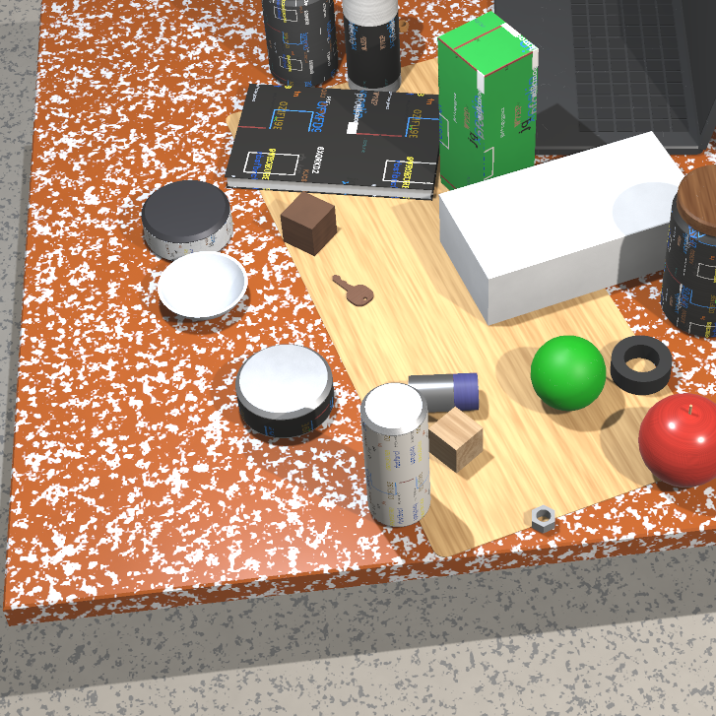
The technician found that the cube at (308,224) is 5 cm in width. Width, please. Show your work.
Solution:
Physical size = 5.0 cm, as given
So the width is 5.0 cm.
